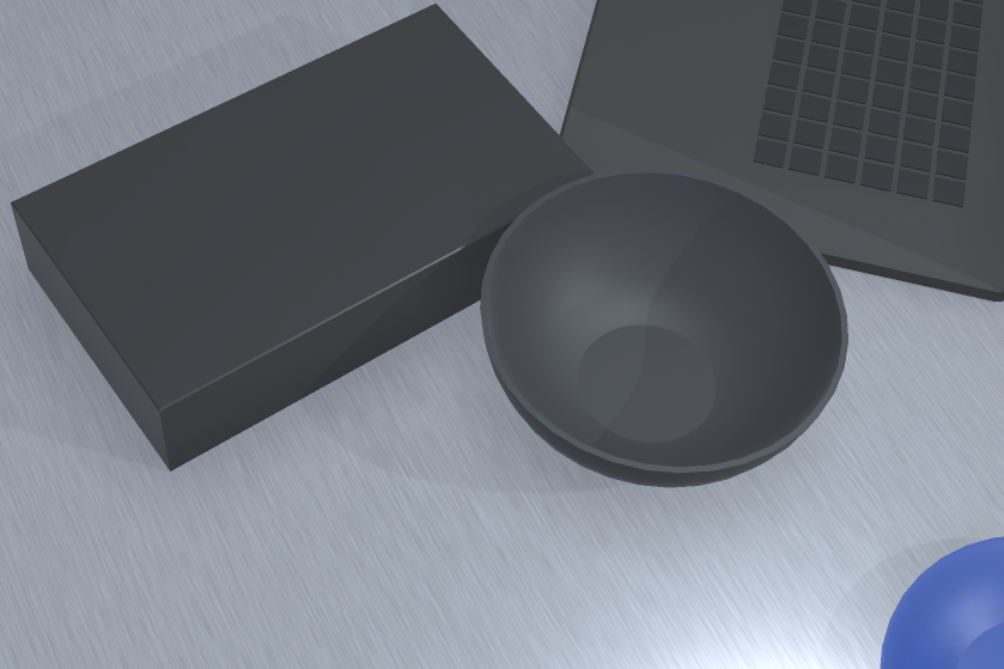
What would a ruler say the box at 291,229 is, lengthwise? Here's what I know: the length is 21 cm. 21 cm
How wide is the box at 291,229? 12.5 cm
